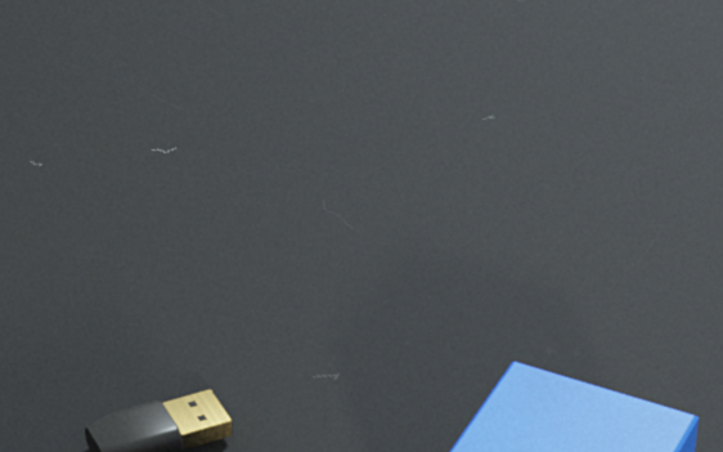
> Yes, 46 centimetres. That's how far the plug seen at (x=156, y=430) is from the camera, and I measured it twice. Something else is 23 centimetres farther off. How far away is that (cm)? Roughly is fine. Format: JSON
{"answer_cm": 69}
